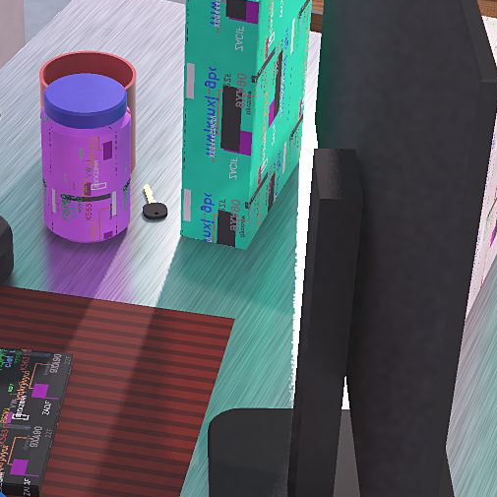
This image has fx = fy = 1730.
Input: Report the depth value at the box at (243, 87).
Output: Approximately 1.35 metres.
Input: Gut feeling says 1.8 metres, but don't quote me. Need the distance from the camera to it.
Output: It's 1.35 metres away.
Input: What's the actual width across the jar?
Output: 0.07 metres, roughly.
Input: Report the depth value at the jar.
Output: 1.38 metres, roughly.
